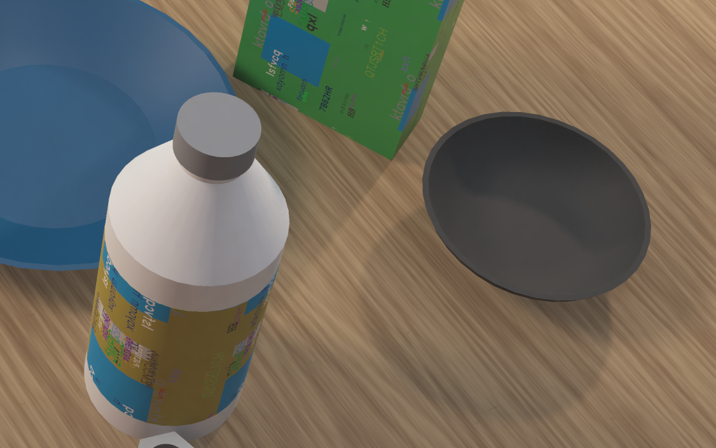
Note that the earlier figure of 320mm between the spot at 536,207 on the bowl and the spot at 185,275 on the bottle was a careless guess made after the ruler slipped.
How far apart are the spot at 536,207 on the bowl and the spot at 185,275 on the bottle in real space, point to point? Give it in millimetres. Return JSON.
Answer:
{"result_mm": 260}
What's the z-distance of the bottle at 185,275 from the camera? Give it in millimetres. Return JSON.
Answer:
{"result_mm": 580}
